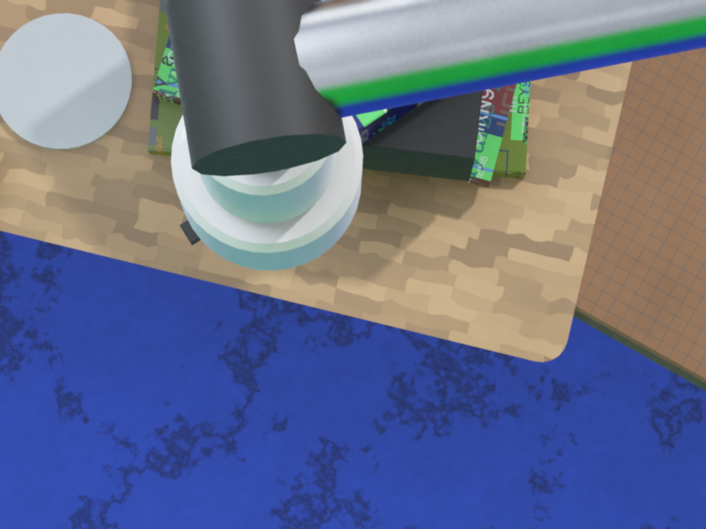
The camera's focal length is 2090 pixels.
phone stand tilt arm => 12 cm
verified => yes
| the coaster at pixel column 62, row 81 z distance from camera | 136.5 cm. |
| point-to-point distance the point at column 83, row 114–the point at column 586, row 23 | 69.4 cm. |
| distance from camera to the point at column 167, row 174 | 135.9 cm. |
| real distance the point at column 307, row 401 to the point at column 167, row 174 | 74 cm. |
